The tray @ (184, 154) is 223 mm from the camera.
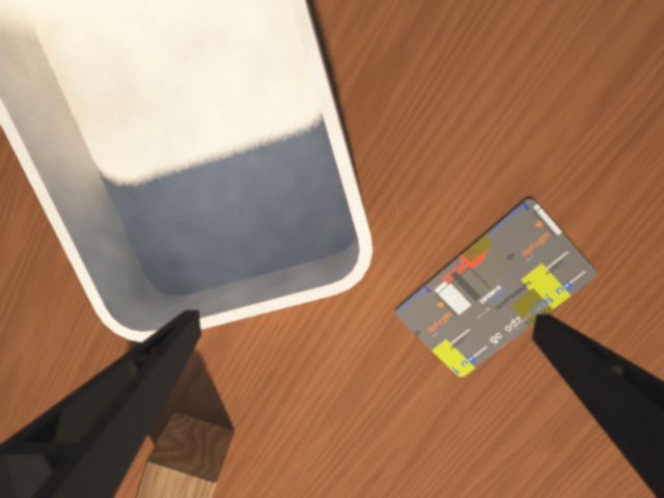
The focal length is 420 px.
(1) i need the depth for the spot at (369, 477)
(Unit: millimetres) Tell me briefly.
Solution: The depth is 289 mm.
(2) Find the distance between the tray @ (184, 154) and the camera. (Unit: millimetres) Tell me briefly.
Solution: 223 mm, going by the figure you gave.
